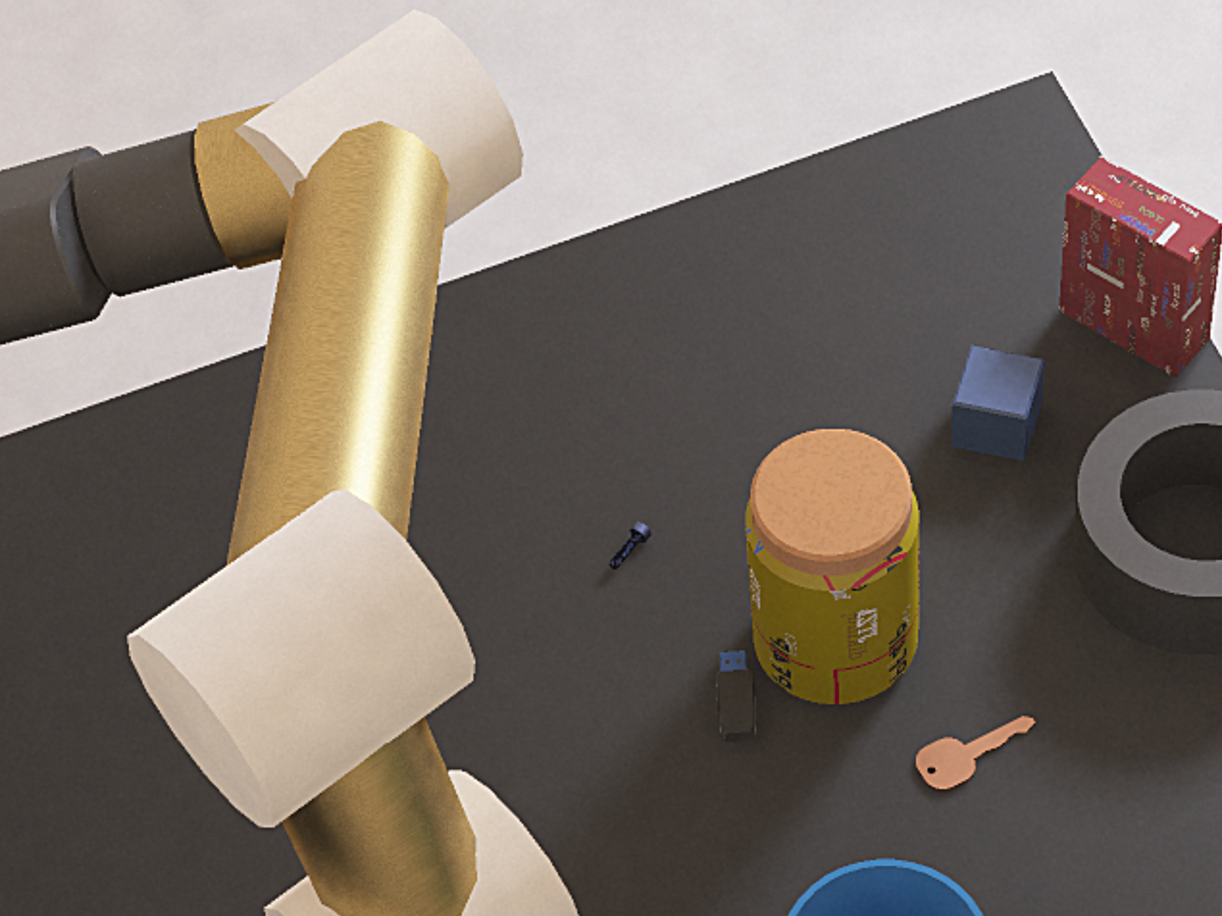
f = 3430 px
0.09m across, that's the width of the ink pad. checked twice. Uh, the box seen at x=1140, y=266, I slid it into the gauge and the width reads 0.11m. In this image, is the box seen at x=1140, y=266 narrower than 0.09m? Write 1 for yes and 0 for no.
0
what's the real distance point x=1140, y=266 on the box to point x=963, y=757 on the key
It comes to 0.34m.
